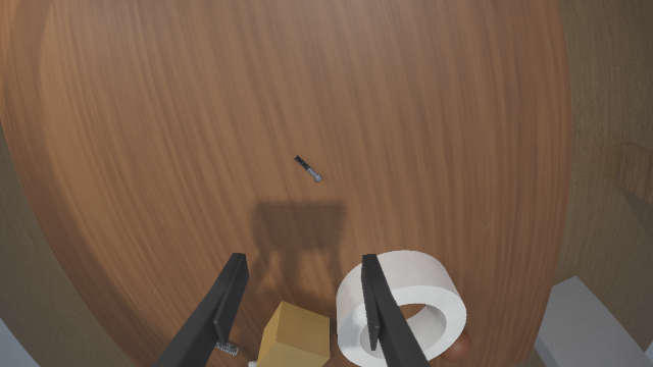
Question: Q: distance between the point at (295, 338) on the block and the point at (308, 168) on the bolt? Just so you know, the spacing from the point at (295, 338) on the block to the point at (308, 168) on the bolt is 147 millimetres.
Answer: 147 millimetres

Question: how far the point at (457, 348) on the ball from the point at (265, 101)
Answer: 293 millimetres

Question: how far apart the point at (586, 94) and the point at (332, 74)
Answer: 1529 millimetres

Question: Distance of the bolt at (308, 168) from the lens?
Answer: 215 millimetres

